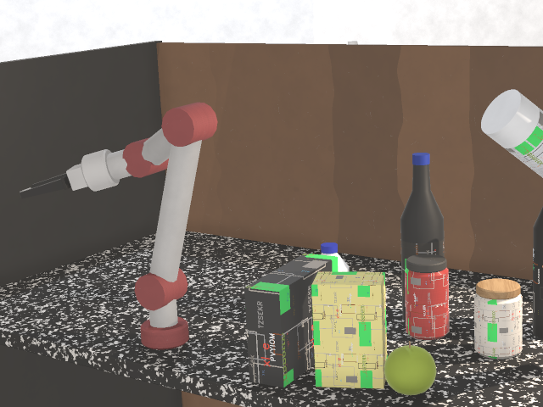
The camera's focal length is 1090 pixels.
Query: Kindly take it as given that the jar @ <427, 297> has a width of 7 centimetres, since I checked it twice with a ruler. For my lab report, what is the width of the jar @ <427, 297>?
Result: You said it's 7 centimetres.
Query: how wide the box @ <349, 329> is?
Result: 11 centimetres
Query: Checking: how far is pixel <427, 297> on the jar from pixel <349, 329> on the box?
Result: 23 centimetres
